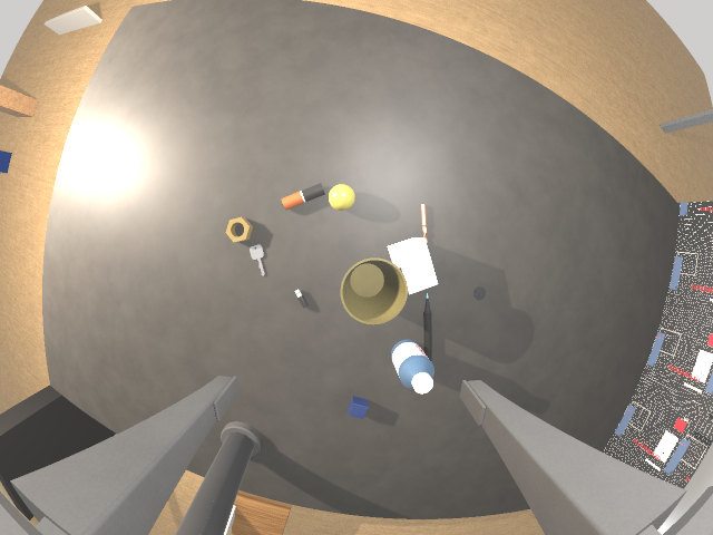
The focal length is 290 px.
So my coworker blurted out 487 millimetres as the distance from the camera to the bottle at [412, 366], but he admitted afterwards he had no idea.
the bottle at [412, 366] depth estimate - 414 millimetres.
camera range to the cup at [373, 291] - 491 millimetres.
